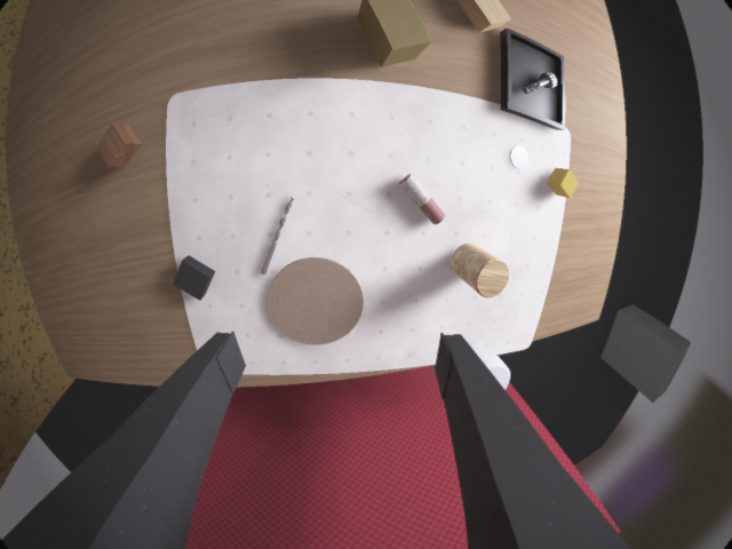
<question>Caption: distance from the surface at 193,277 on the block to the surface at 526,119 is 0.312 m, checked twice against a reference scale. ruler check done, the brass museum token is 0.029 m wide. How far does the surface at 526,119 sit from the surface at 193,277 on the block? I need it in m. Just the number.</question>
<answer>0.312</answer>
